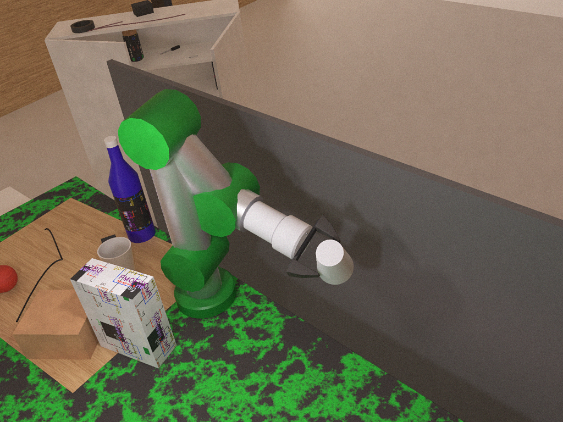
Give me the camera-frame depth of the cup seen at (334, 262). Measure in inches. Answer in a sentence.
The range from the camera to the cup seen at (334, 262) is 41.4 in.
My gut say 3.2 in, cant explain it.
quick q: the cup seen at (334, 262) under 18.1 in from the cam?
no
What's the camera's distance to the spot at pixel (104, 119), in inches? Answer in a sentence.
The spot at pixel (104, 119) is at a depth of 105.3 in.
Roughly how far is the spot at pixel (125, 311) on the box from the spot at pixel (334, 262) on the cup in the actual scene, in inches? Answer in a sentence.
A string stretched from the spot at pixel (125, 311) on the box to the spot at pixel (334, 262) on the cup would measure 16.4 in.
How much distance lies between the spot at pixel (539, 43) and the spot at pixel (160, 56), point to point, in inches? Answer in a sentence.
As the crow flies, the spot at pixel (539, 43) to the spot at pixel (160, 56) is 117.5 in.
